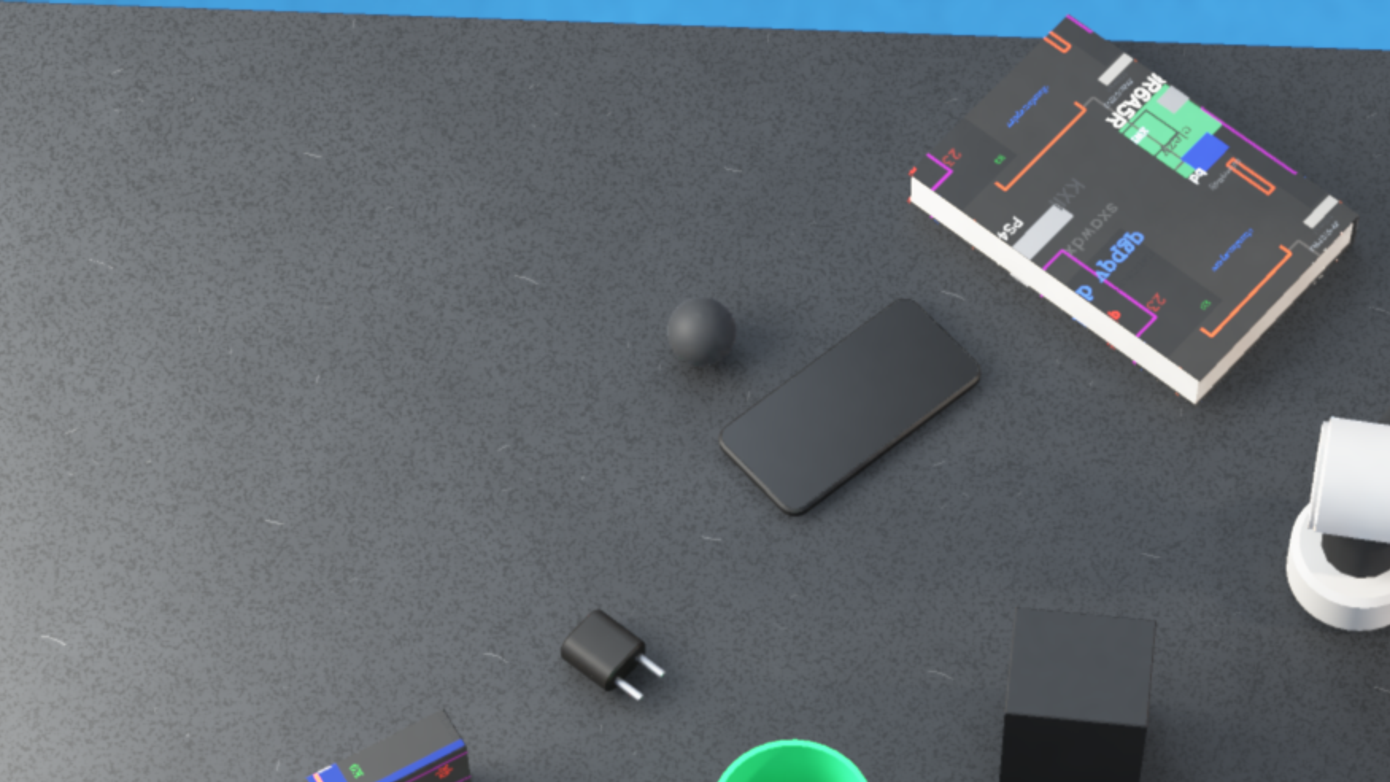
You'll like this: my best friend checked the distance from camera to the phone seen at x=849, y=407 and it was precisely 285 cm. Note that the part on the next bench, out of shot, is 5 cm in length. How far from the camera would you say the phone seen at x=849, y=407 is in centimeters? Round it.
285 cm
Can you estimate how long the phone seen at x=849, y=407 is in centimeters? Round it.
15 cm
